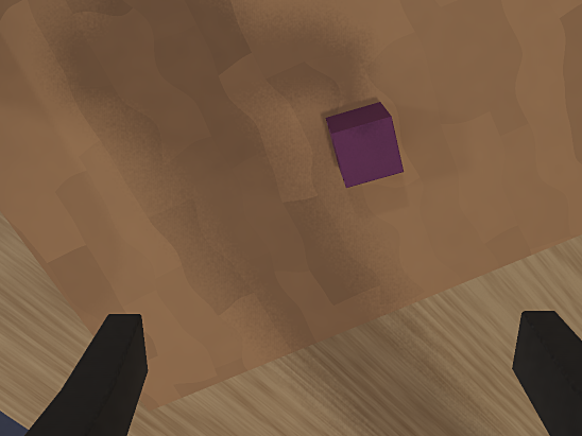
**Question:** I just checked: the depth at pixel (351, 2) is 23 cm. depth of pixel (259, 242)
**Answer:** 27.2 cm

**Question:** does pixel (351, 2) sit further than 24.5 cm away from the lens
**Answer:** no

